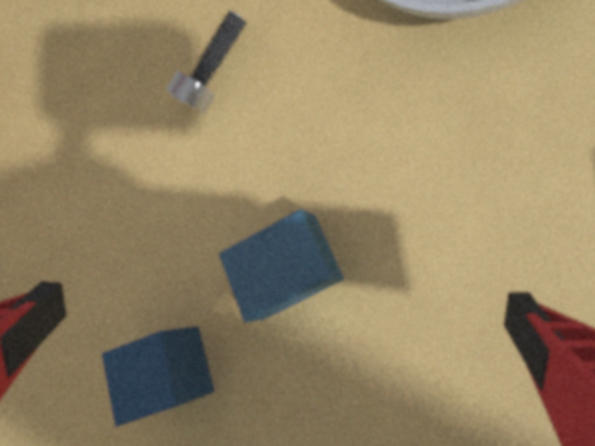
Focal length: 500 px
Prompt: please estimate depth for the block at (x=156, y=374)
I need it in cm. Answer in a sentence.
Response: The scene depth at the block at (x=156, y=374) is 18.4 centimeters.

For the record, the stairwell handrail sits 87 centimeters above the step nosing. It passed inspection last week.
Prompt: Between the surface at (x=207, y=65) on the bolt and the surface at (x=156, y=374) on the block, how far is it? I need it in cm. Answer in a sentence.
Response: Between the surface at (x=156, y=374) on the block and the surface at (x=207, y=65) on the bolt, the distance is 12.3 centimeters.

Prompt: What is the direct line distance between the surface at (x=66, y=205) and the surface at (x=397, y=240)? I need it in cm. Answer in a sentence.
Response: A string stretched from the surface at (x=66, y=205) to the surface at (x=397, y=240) would measure 15.7 centimeters.

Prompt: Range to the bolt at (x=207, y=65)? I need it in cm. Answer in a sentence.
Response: The camera is separated from the bolt at (x=207, y=65) by 21 centimeters.

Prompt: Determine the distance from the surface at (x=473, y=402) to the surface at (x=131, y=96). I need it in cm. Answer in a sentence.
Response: The straight-line distance between the surface at (x=473, y=402) and the surface at (x=131, y=96) is 19.4 centimeters.

